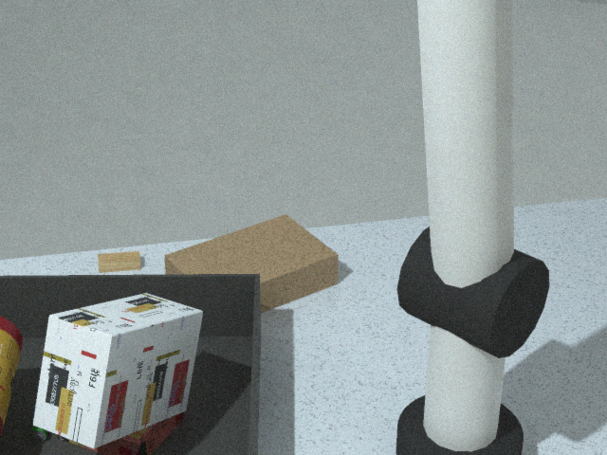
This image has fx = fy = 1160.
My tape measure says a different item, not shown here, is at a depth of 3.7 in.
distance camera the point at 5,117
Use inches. 127.5
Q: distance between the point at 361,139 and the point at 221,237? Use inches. 74.9
